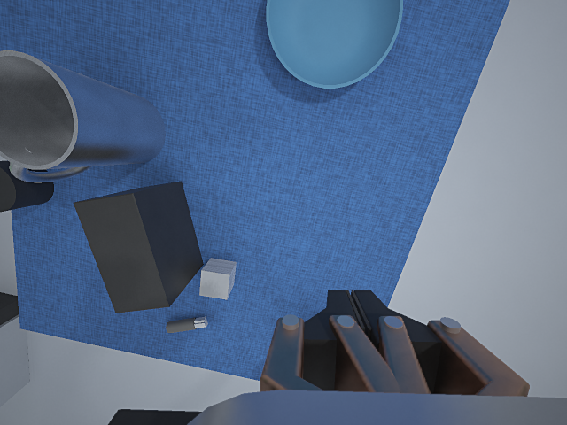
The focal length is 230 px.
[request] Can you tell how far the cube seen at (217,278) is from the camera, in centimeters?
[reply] 27.3
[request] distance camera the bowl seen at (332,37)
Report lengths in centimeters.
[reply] 23.4
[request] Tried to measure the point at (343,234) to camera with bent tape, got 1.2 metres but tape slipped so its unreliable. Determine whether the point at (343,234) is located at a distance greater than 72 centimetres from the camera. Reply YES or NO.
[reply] NO
